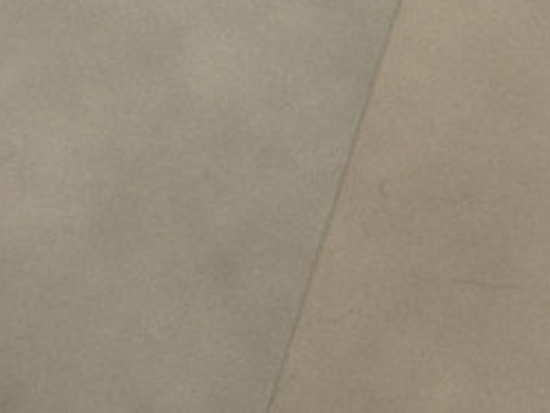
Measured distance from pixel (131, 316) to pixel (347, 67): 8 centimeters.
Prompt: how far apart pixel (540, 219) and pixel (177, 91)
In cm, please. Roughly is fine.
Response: roughly 9 centimeters

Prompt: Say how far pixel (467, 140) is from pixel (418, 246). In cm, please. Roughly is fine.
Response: roughly 3 centimeters

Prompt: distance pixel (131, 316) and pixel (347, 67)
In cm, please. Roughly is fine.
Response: 8 centimeters

